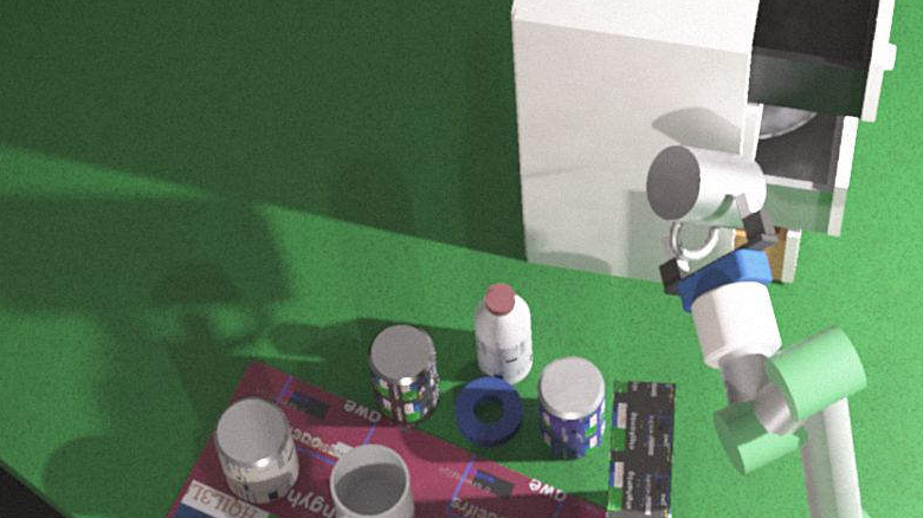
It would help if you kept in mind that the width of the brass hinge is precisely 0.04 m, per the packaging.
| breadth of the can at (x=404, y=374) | 0.06 m |
